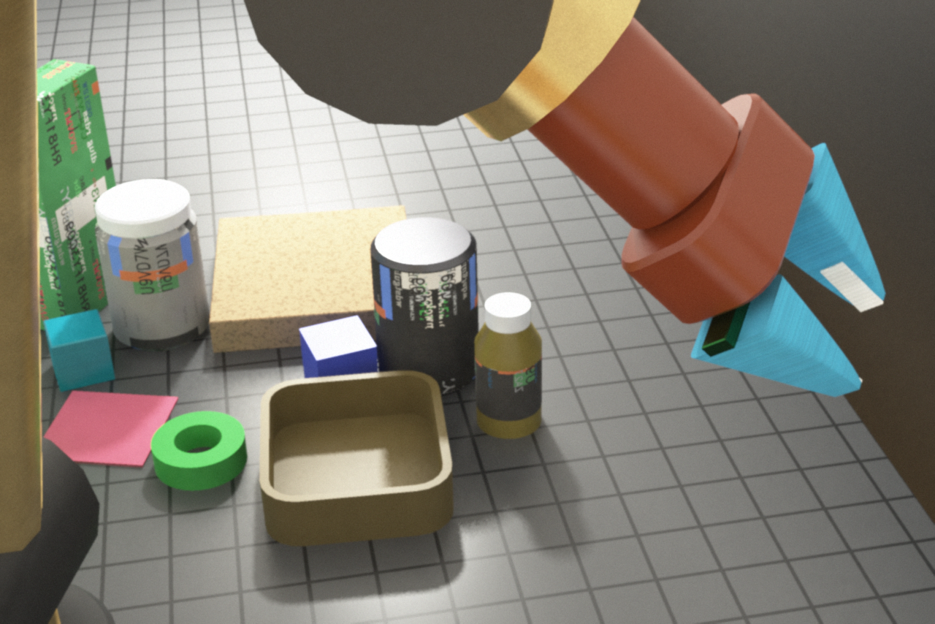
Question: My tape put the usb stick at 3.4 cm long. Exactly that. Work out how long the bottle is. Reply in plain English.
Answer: It's 10.1 cm long.

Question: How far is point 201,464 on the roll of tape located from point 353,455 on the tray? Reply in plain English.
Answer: Around 10.1 cm, point to point.

